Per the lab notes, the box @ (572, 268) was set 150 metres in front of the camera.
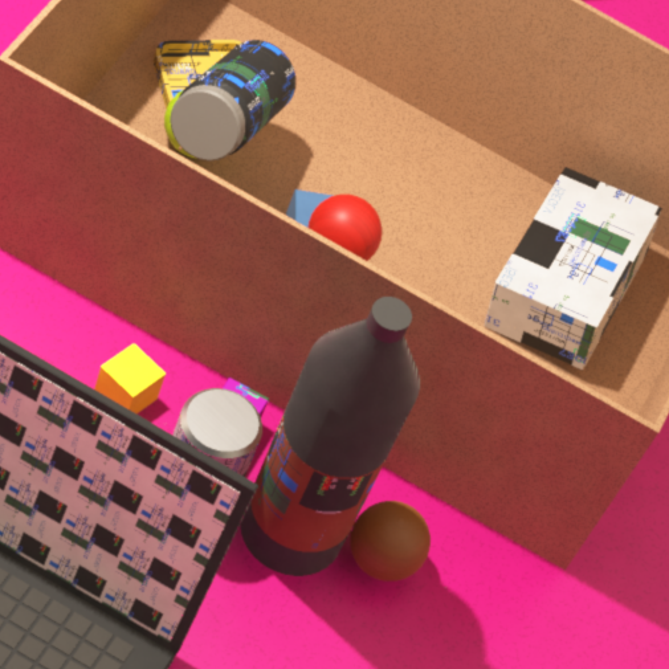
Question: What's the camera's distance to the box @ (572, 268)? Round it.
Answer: 150 metres can't be right. It looks like about 2 metres.

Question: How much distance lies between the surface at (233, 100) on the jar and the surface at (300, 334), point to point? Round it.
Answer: 0.2 metres

